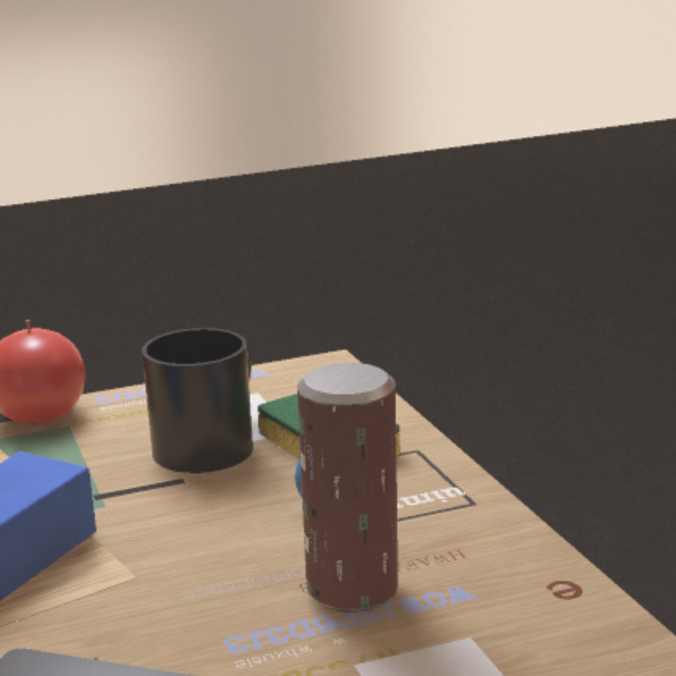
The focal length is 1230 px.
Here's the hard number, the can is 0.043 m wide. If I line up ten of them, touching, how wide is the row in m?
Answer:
0.43 m.
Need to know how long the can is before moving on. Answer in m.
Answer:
Approx. 0.118 m.
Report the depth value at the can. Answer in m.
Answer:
Approx. 0.555 m.
